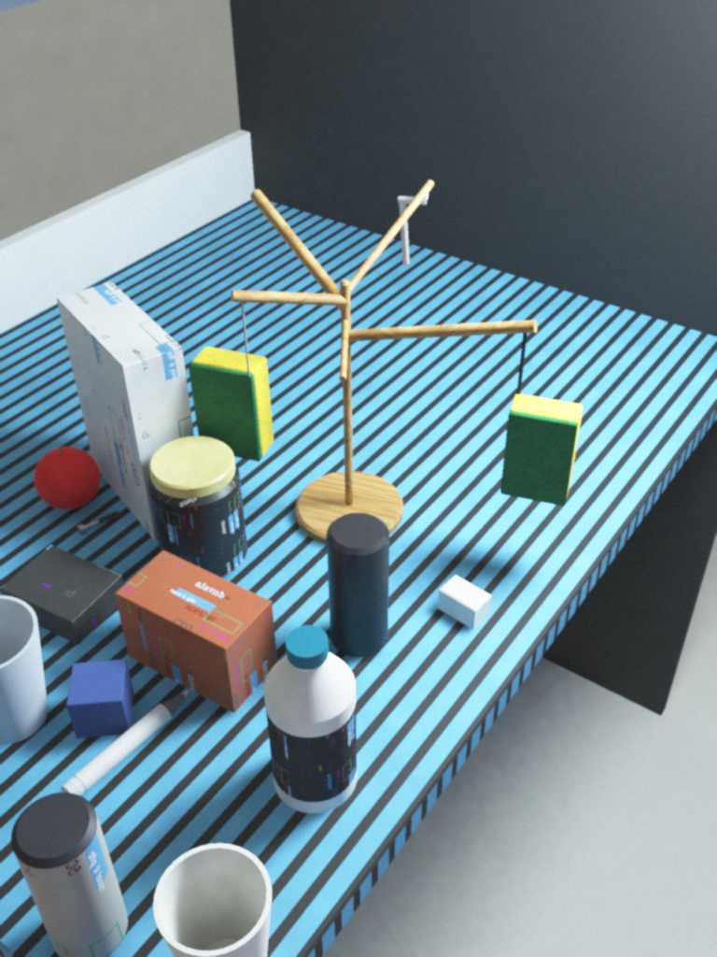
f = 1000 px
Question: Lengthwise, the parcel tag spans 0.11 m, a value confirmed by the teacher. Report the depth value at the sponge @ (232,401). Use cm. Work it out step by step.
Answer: Physical size ≈ 10.5 cm
Edges: (226, 350), (235, 456)
Size in pixels = √((235 − 226)² + (456 − 350)²) = 106 px
Depth = focal length × physical size / size in pixels = 1000 × 10.5 / 106 = 99.1 cm
